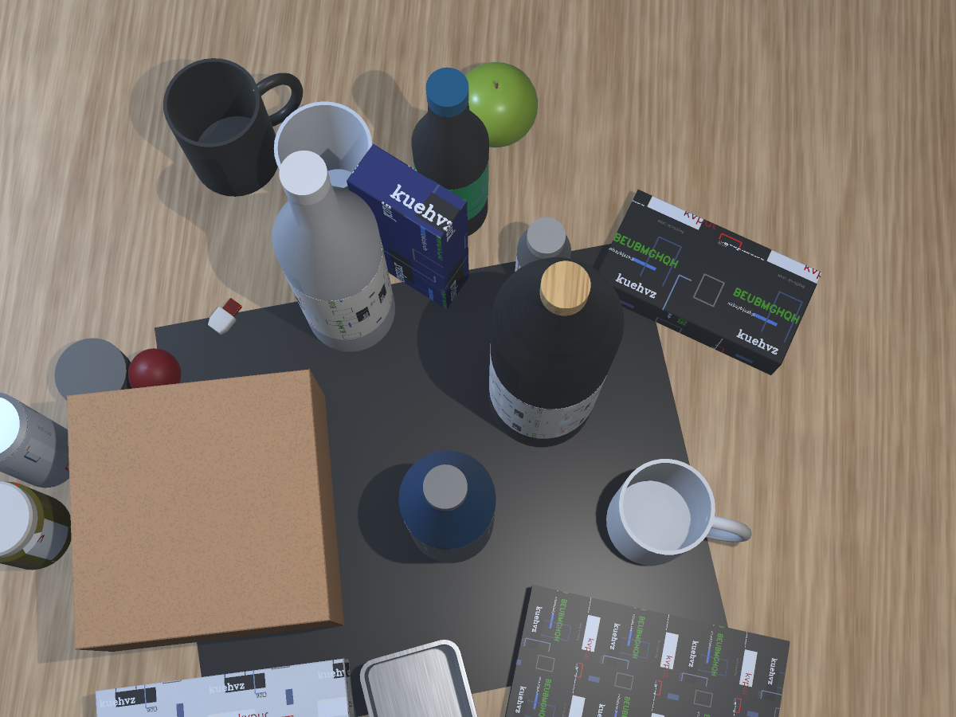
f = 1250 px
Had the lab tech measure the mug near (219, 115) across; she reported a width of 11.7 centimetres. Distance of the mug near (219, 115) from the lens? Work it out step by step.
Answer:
Physical size ≈ 11.7 cm (from the question)
Opposite edges: (164, 114), (274, 138)
Size in pixels = √((274 - 164)² + (138 - 114)²) = 113 px
Depth = focal length · physical size / size in pixels = 1250 · 11.7 / 113 = 129.4 cm
